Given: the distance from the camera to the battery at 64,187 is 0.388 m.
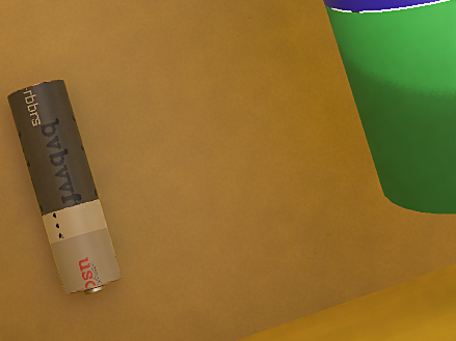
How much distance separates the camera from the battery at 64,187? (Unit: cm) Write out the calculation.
Distance from the camera ≈ 38.8 cm (your figure)
So the depth is 38.8 cm.
